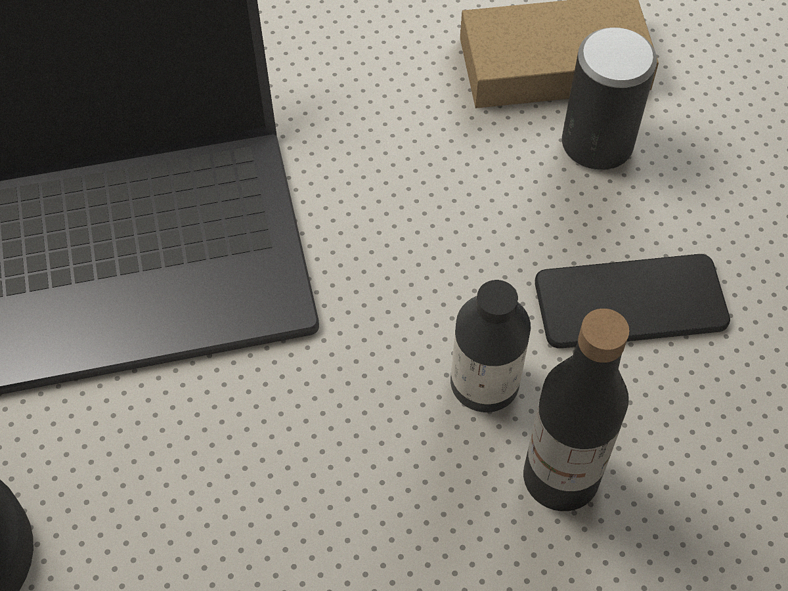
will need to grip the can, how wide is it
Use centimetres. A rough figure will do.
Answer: 6 cm
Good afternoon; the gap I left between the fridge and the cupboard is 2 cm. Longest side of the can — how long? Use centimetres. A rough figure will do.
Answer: 13 cm
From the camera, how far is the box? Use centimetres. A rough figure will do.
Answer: 119 cm
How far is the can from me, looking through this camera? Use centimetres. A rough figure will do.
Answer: 107 cm
